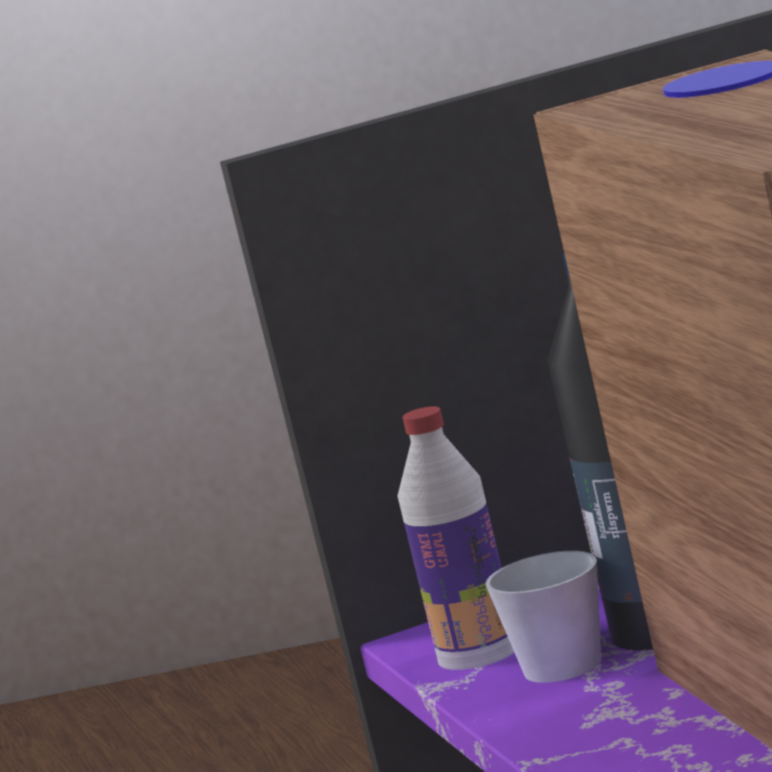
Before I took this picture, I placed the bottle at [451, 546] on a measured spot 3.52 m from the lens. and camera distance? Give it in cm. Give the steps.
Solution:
Depth: about 352.0 cm (your figure)
No estimate is needed, so the answer is 352.0 cm.
